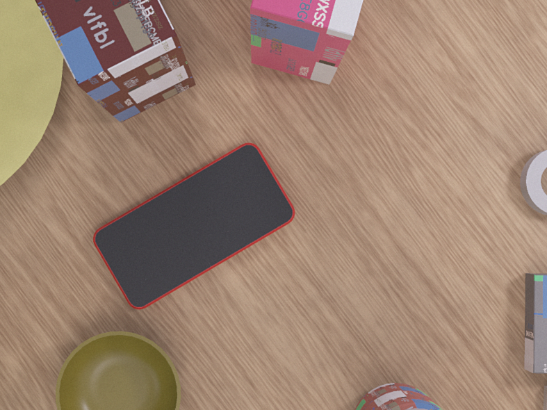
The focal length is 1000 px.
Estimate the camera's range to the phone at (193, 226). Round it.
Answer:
The distance between the lens and the phone at (193, 226) is 32 inches.
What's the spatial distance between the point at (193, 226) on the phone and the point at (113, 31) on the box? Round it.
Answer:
The vector from the point at (193, 226) on the phone to the point at (113, 31) on the box has a length of 9 inches.
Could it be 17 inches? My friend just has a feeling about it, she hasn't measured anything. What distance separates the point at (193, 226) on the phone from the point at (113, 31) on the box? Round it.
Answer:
A straight line from the point at (193, 226) on the phone to the point at (113, 31) on the box would be 9 inches long.
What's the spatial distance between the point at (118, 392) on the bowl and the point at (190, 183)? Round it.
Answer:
Taking depth into account, the point at (118, 392) on the bowl and the point at (190, 183) are 7 inches apart.
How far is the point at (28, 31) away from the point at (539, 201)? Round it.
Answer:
Going straight from the point at (28, 31) to the point at (539, 201) covers 17 inches.
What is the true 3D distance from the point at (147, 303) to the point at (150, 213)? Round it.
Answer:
Taking depth into account, the point at (147, 303) and the point at (150, 213) are 3 inches apart.
